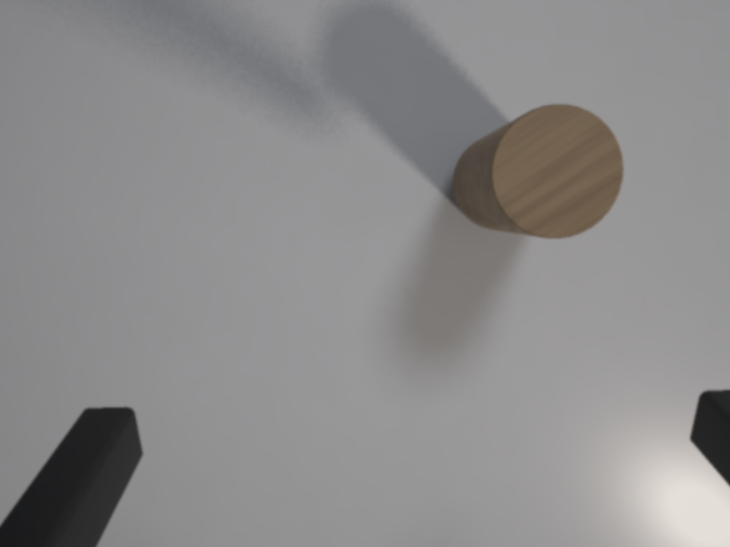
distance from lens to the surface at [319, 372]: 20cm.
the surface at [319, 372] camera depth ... 20cm
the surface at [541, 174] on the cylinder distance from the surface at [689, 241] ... 9cm
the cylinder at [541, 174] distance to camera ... 13.8cm
